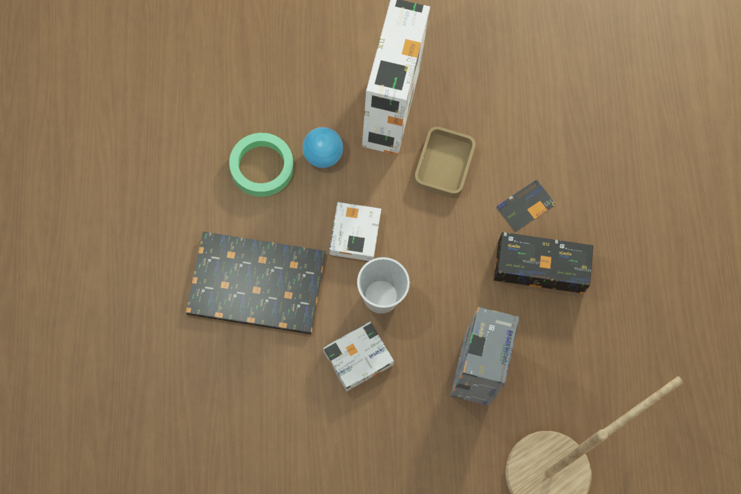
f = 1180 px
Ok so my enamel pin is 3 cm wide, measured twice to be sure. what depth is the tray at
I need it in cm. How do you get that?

Real size: about 8.1 cm
Edges: (421, 155), (467, 169)
Size in pixels = sqrt((467 - 421)^2 + (169 - 155)^2) = 48 px
Depth = focal length * real size / size in pixels = 1180 * 8.1 / 48 = 199.1 cm
